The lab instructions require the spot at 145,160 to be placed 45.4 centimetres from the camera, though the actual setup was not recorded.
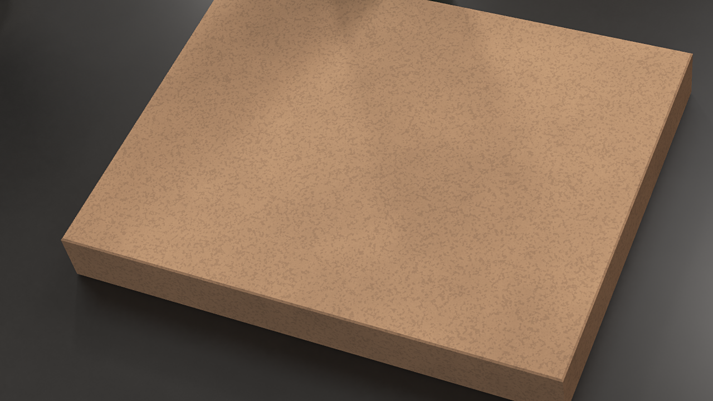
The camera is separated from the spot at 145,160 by 73.6 centimetres.
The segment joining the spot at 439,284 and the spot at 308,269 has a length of 5.8 centimetres.
